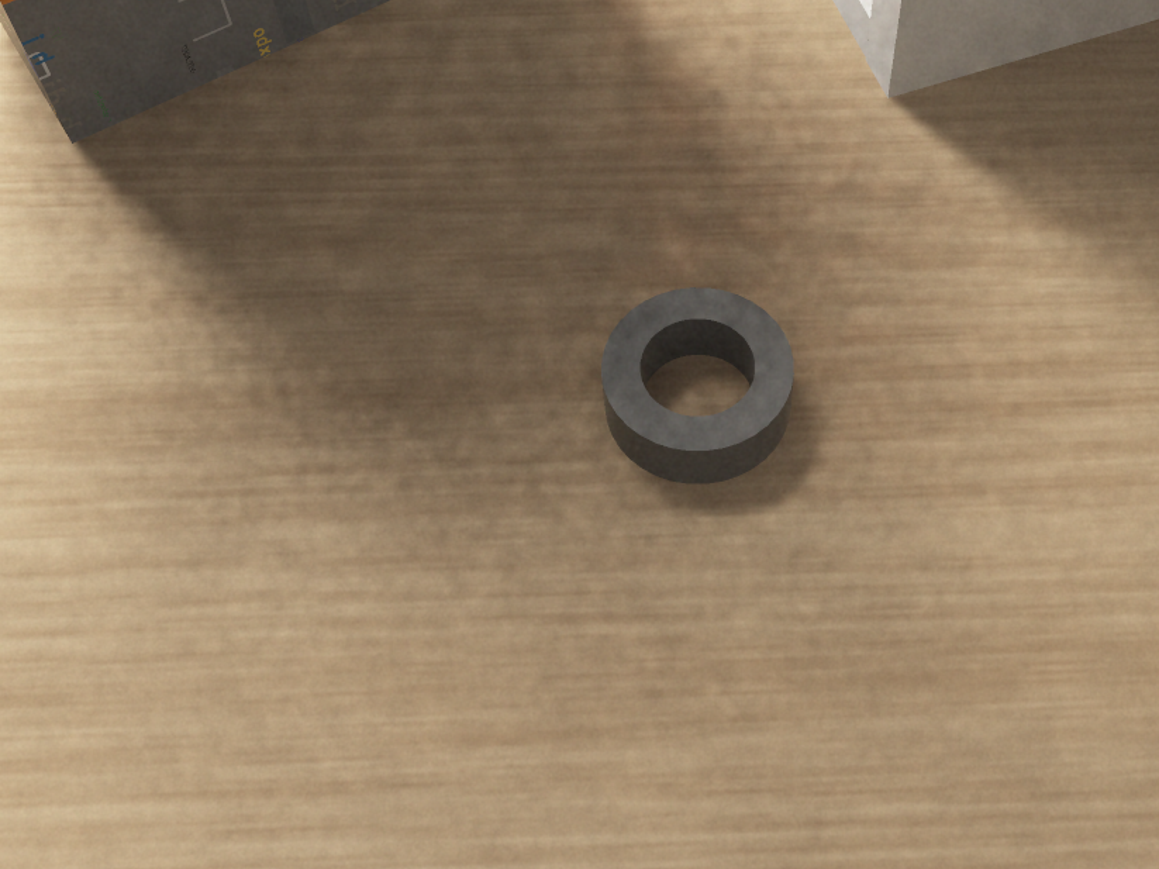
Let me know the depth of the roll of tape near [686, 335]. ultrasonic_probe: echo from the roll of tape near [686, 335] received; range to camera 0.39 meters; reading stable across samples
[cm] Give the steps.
Distance = 39.0 cm (your figure)
So the depth is 39.0 cm.
